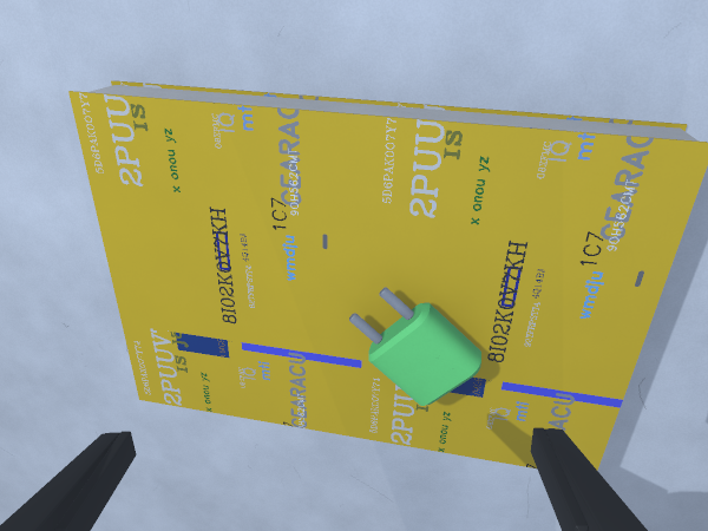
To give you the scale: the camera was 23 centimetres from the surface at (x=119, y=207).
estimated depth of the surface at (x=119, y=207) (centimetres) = 23
